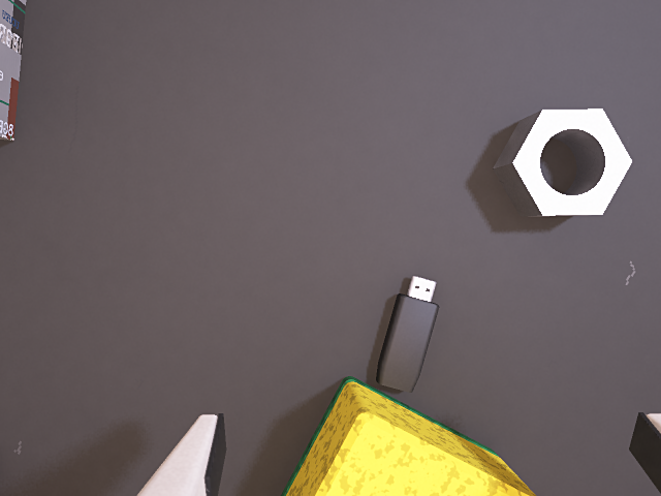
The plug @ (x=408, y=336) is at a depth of 185 mm.
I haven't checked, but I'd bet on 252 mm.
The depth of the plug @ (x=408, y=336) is 185 mm.
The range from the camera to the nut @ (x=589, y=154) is 186 mm.
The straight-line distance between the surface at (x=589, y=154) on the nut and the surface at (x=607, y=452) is 101 mm.
